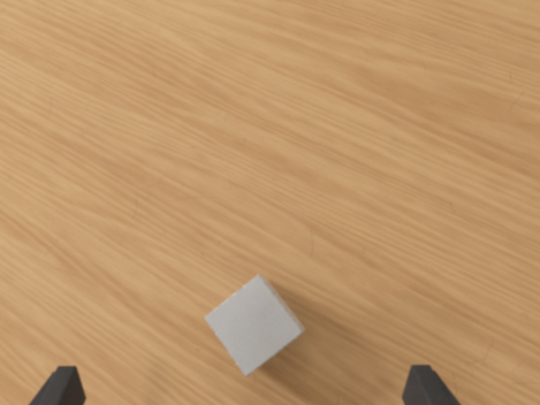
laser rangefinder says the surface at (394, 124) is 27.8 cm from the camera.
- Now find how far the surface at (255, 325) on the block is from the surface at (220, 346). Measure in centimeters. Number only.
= 5.2
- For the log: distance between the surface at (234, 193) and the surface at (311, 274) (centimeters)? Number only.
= 7.7
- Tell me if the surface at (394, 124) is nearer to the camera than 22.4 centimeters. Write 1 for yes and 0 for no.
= 0
